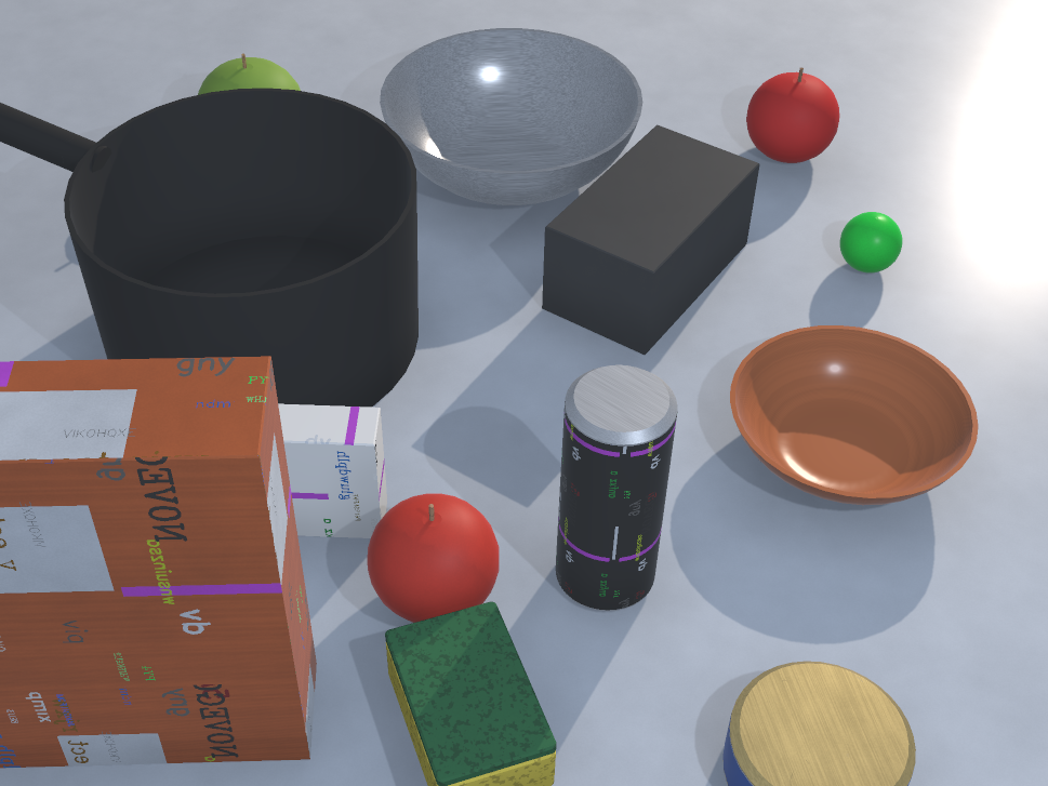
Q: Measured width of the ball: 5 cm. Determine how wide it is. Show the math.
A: True span ~ 5.0 cm (as stated)
No estimate is needed, so the answer is 5.0 cm.
